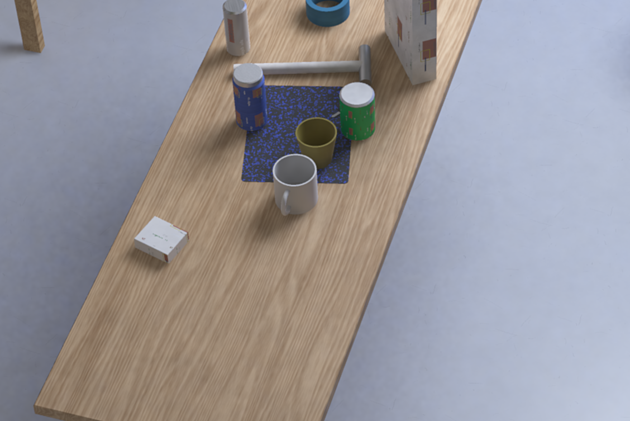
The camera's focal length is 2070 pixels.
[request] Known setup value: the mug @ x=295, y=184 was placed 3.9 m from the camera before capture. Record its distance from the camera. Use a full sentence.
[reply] The distance from the camera to the mug @ x=295, y=184 is 3.9 m.
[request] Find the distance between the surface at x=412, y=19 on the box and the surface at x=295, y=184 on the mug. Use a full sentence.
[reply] The 3D distance between the surface at x=412, y=19 on the box and the surface at x=295, y=184 on the mug comes to 0.38 m.
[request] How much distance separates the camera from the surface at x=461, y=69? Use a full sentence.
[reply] Seen from the camera, the surface at x=461, y=69 lies at a depth of 5.18 m.
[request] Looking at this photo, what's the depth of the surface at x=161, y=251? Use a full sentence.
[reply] The distance from the camera to the surface at x=161, y=251 is 3.77 m.
